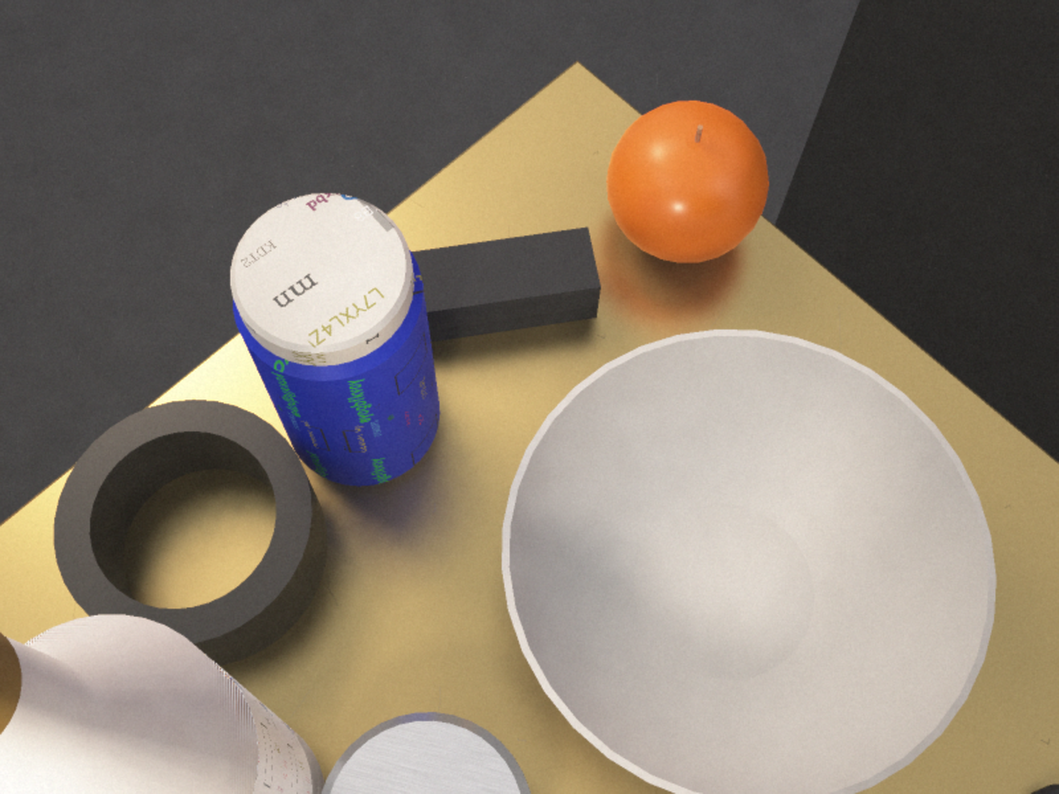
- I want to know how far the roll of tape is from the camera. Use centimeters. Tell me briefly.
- The distance between the lens and the roll of tape is 55 centimeters.
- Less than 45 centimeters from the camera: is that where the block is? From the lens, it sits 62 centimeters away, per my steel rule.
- no
